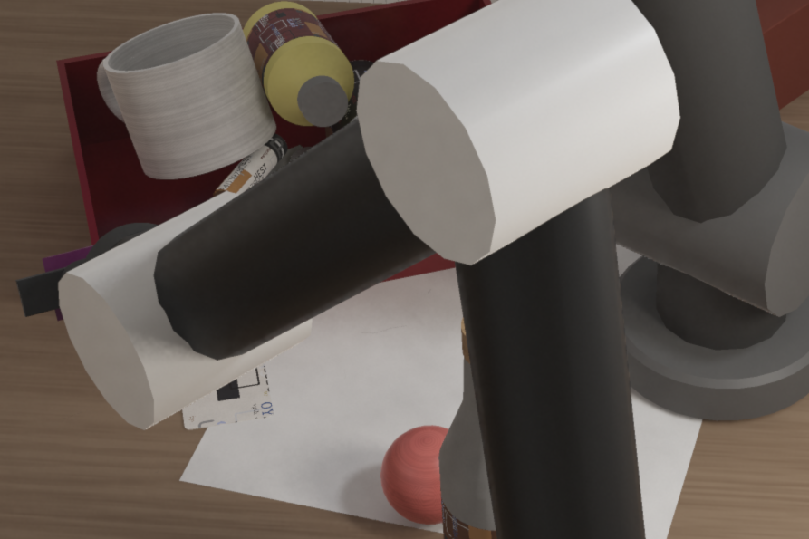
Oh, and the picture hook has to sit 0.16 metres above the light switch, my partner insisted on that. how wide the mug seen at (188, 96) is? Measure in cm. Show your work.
Distance ≈ 142.3 cm
Edge pixels: (122, 120), (256, 73)
Size in the image = √((256 − 122)² + (120 − 73)²) = 142 px
Focal length ≈ 2220 px
Physical size = distance × size in the image / focal length = 142.3 × 142 / 2220 = 9.1 cm
